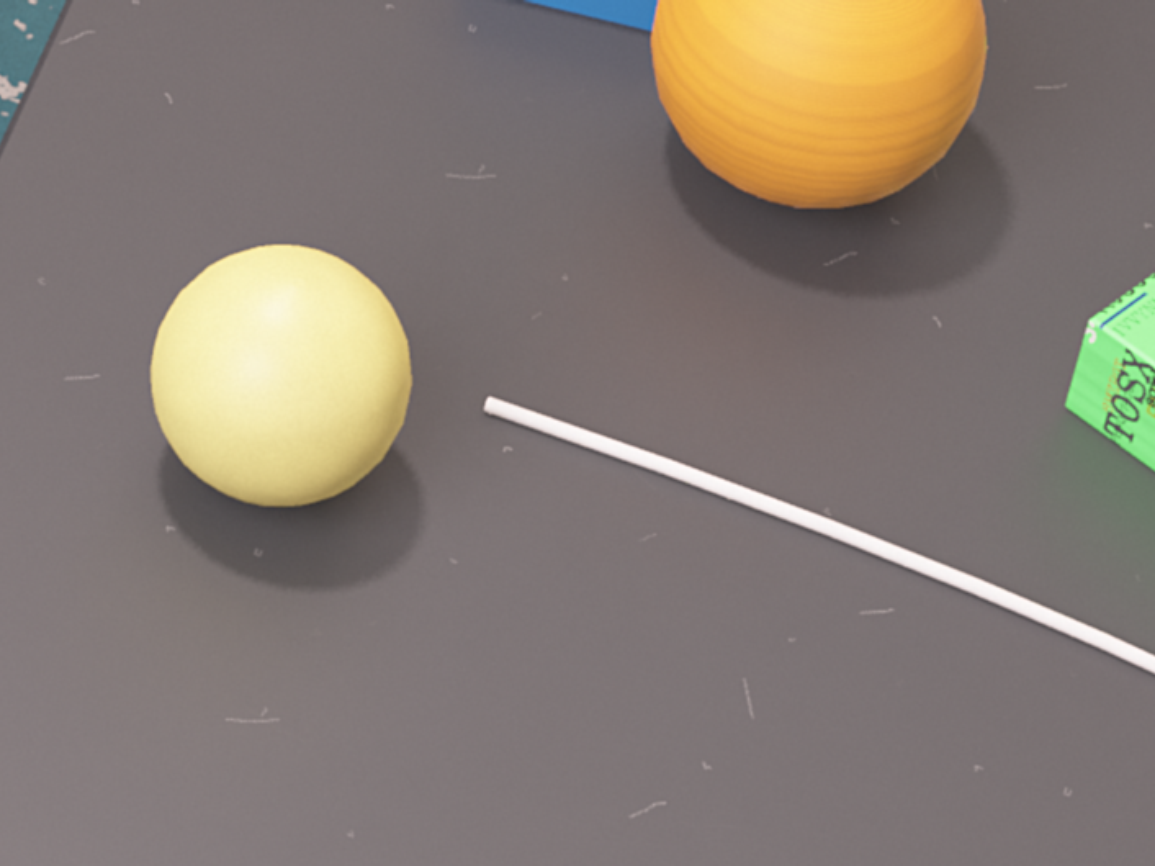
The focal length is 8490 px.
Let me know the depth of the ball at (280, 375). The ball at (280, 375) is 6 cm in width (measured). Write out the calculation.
Real span = 6.0 cm (as stated)
Endpoints: (170, 309), (391, 442)
Span in pixels = √((391 - 170)² + (442 - 309)²) = 258 px
Distance = focal length × real span / span in pixels = 8490 × 6.0 / 258 = 197.4 cm
